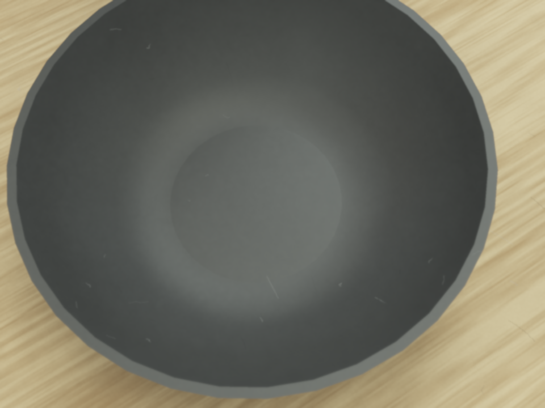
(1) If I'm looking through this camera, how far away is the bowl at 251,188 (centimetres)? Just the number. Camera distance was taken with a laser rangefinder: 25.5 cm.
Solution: 25.5
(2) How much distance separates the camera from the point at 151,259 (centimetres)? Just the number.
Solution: 24.2
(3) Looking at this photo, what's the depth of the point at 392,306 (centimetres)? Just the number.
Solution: 21.6
